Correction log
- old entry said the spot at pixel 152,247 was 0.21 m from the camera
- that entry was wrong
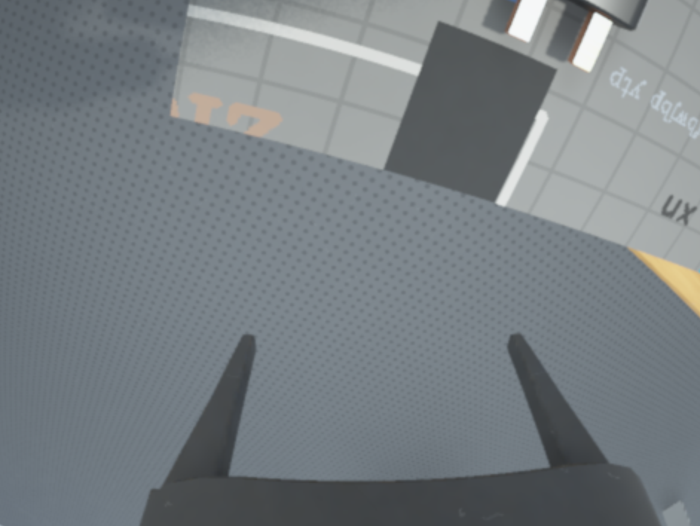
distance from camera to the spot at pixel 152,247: 0.937 m
